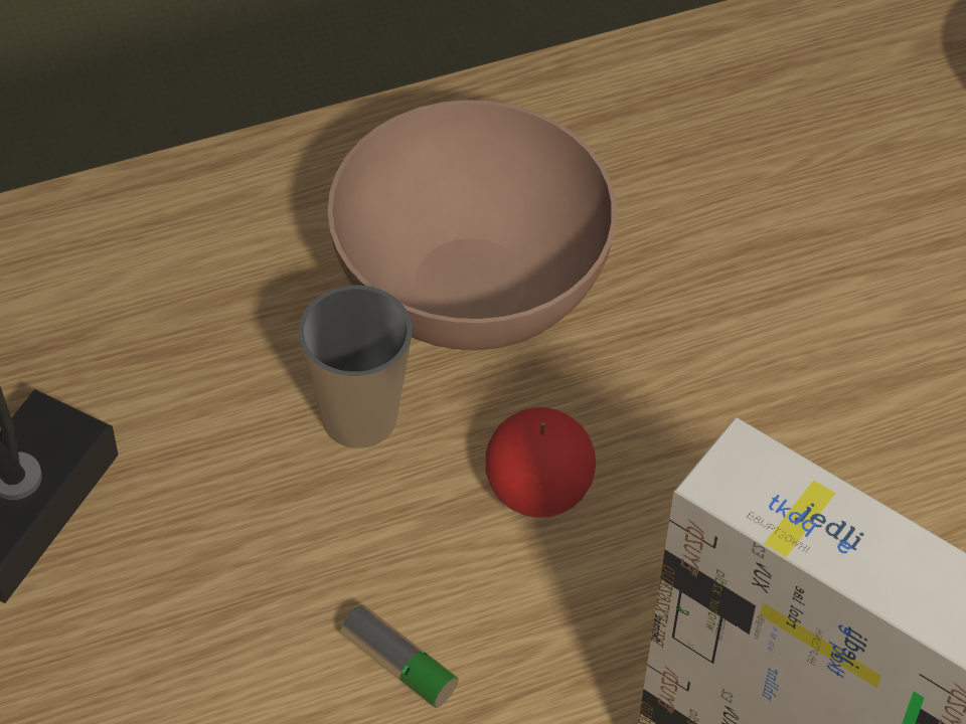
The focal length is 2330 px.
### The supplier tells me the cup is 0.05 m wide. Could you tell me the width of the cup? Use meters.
0.05 m

